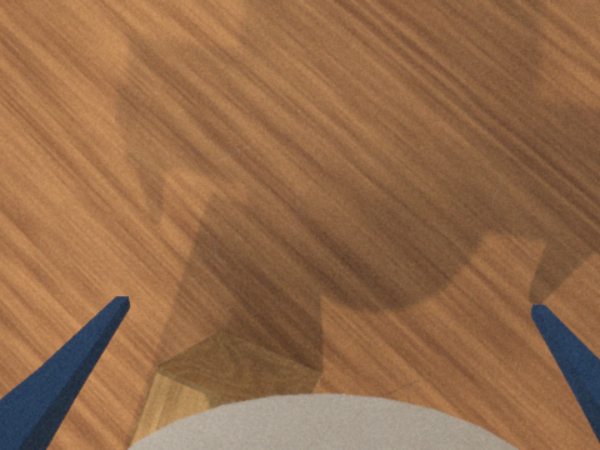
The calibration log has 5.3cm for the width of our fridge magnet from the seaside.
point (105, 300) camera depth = 16.3cm
